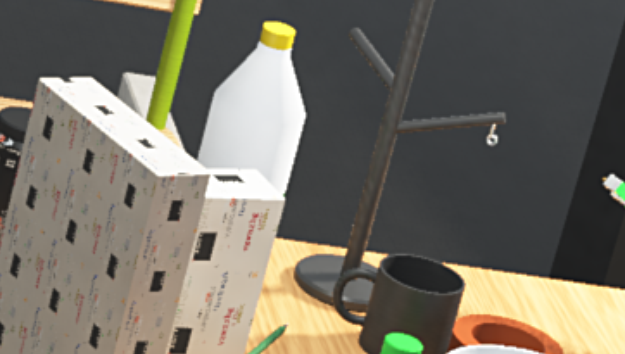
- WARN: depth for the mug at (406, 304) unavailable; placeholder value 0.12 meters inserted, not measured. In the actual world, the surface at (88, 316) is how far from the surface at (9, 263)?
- 0.13 meters.
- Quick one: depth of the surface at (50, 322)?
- 3.28 meters.
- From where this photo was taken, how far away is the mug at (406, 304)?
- 3.56 meters.
